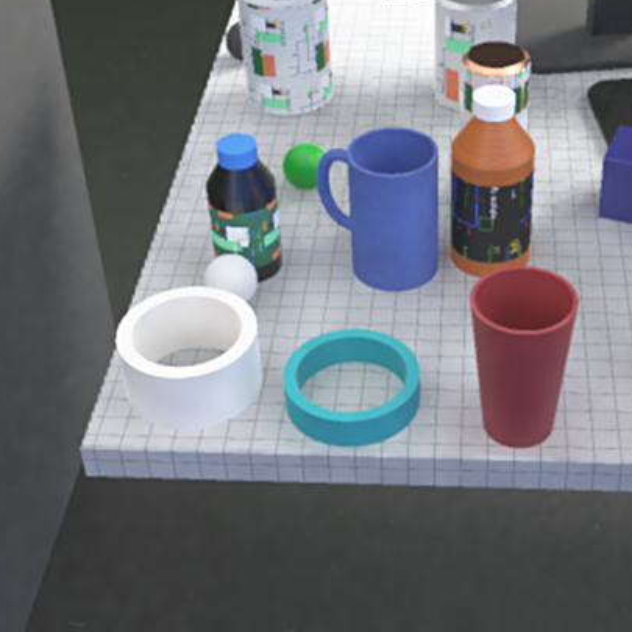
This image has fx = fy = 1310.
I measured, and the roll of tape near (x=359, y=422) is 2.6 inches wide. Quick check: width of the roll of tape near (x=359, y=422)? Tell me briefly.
2.6 inches wide.
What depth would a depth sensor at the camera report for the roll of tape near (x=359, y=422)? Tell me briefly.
The camera is 24.7 inches from the roll of tape near (x=359, y=422).
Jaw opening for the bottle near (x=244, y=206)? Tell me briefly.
1.4 inches wide.
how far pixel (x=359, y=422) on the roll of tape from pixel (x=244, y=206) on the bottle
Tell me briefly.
It comes to 5.8 inches.
